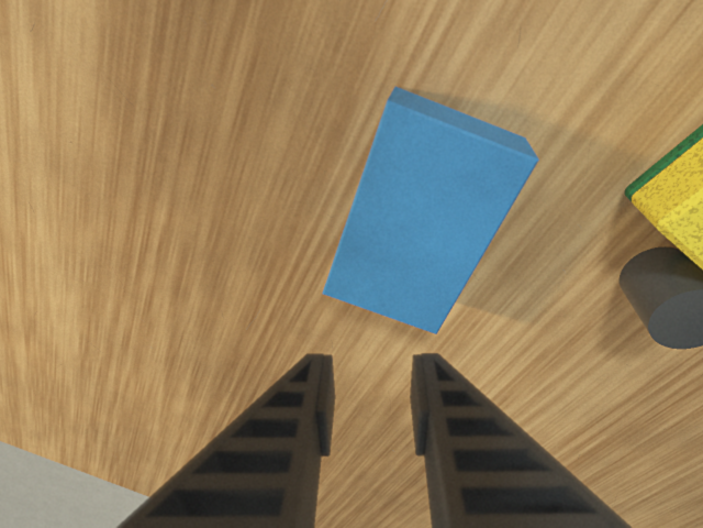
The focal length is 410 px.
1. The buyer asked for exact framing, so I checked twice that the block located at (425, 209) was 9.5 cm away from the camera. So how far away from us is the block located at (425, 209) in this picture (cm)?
9.5 cm
